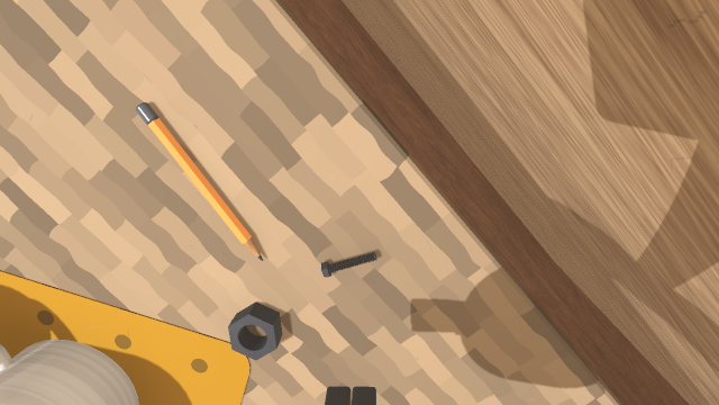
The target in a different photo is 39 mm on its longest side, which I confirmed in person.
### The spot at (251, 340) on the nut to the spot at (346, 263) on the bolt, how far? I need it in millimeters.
~75 mm

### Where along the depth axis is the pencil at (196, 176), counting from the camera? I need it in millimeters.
~206 mm

